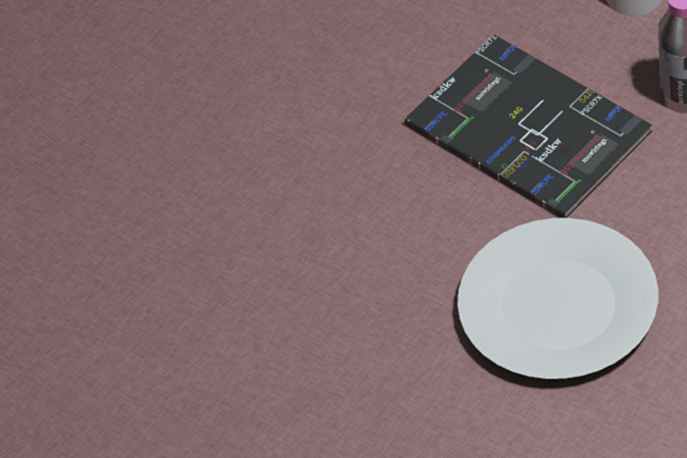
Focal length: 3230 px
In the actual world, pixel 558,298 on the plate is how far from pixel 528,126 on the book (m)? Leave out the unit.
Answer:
0.21
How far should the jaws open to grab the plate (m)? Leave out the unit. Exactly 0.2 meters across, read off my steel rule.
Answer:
0.2
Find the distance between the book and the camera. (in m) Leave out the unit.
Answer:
3.41
